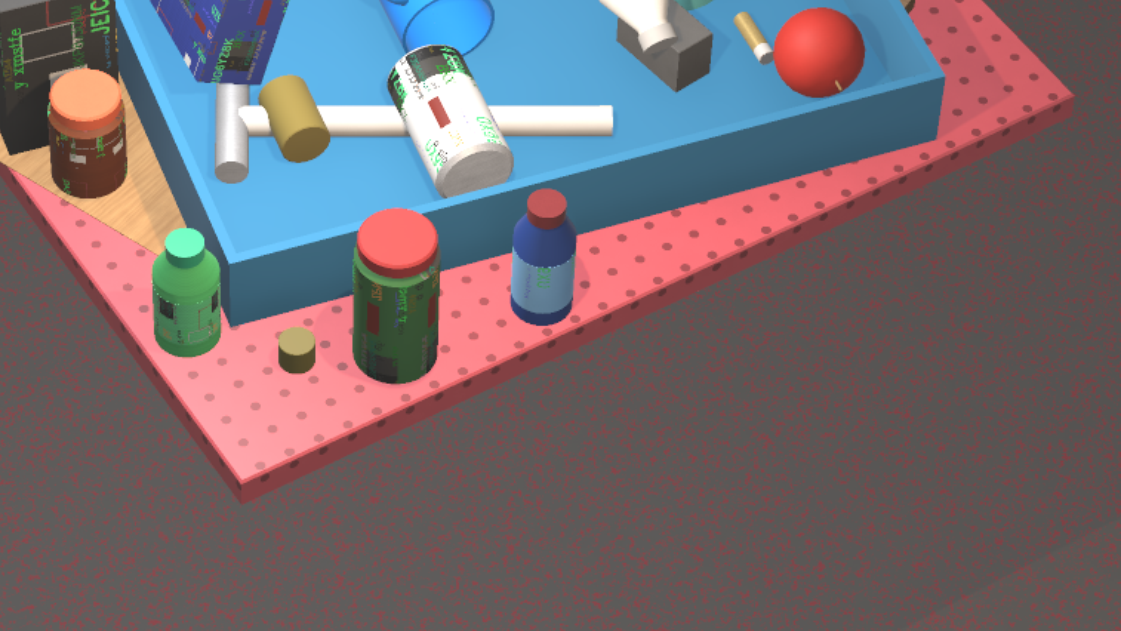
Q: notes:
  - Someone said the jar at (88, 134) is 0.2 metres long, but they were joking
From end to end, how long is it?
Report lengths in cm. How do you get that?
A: Depth ≈ 355.2 cm
Opposite edges: (84, 69), (90, 197)
Span in the image = √((90 − 84)² + (197 − 69)²) = 128 px
Focal length ≈ 4500 px
Real span = depth × span in the image ÷ focal length = 355.2 × 128 ÷ 4500 = 10.1 cm
